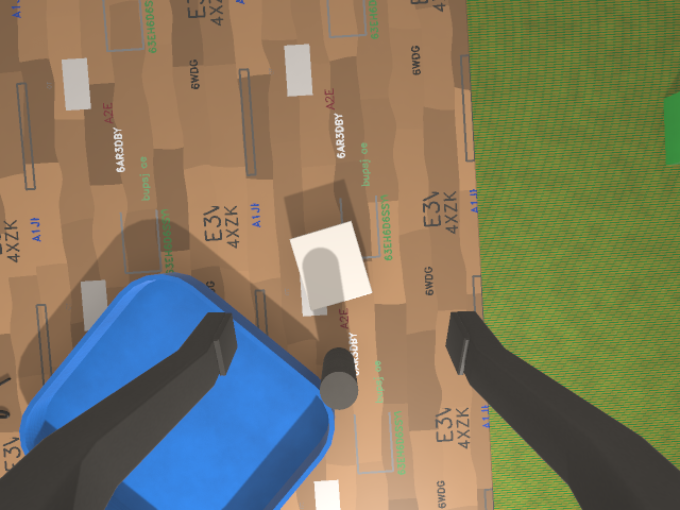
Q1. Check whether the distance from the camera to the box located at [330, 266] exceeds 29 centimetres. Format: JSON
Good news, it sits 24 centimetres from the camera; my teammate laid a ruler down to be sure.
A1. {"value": false}

